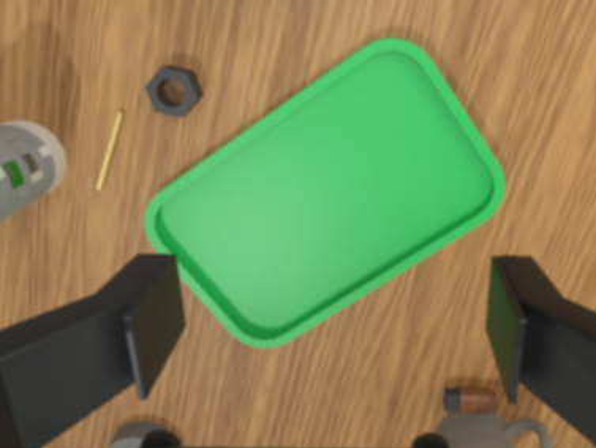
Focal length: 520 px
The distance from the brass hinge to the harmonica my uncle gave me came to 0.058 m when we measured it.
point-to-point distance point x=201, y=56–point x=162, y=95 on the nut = 0.04 m
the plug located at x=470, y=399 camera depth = 0.45 m
